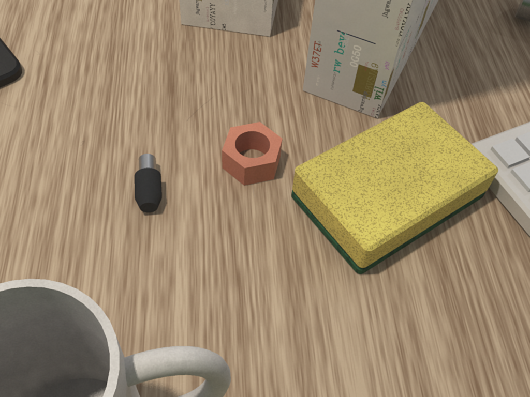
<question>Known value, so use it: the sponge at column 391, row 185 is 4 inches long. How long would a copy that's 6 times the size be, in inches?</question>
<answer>24 inches</answer>
